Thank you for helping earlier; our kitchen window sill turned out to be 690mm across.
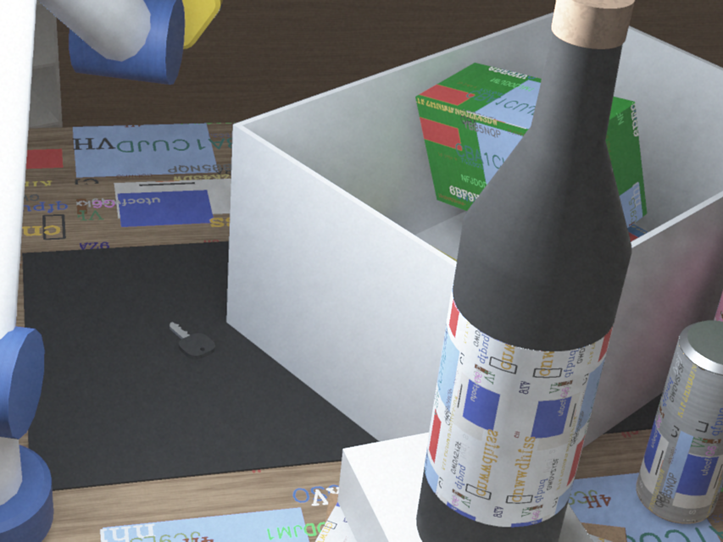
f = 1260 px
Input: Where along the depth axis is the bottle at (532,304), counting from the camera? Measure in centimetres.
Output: 53.8
